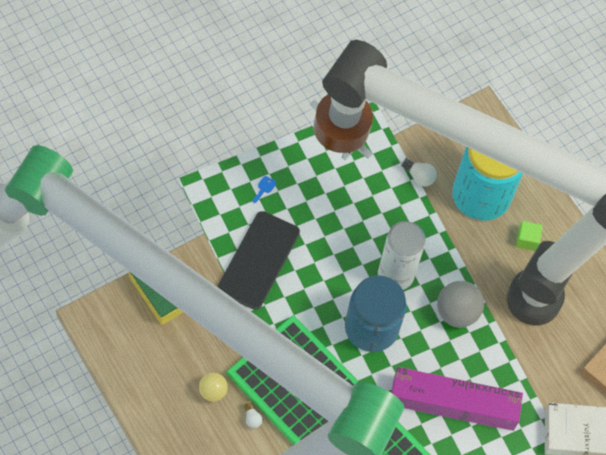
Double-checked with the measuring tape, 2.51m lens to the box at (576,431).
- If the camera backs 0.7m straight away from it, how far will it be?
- 3.21m
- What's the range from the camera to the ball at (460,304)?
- 2.55m
